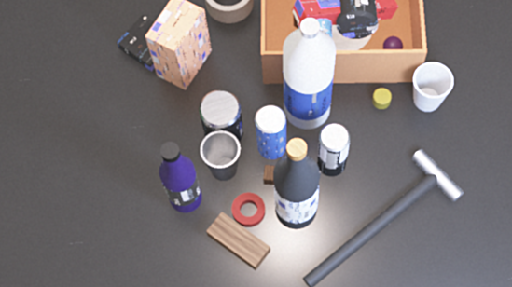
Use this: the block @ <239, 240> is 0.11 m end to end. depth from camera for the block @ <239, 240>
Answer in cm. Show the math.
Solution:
True size ≈ 11.0 cm (your figure)
Endpoints: (213, 222), (263, 259)
Size in the image = √((263 - 213)² + (259 - 222)²) = 62 px
Focal length ≈ 880 px
Distance from the camera = focal length · true size / size in the image = 880 · 11.0 / 62 = 156.1 cm
